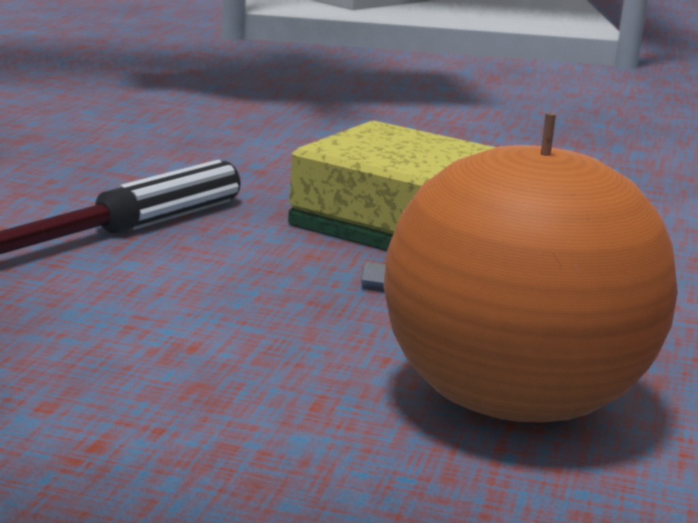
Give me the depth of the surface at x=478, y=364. 0.314 metres
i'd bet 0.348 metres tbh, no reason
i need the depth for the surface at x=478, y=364 0.314 metres
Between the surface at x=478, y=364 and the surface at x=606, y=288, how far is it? 0.034 metres
